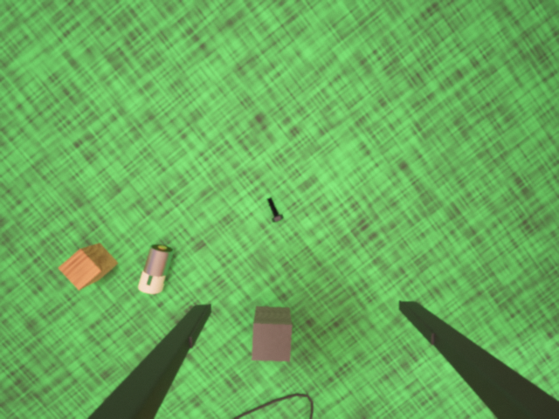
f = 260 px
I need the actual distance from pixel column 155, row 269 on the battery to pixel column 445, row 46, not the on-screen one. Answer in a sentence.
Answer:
I get 0.418m.
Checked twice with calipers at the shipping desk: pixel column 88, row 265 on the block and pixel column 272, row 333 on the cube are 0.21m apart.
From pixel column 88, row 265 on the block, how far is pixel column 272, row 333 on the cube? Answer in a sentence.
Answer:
It comes to 0.21m.
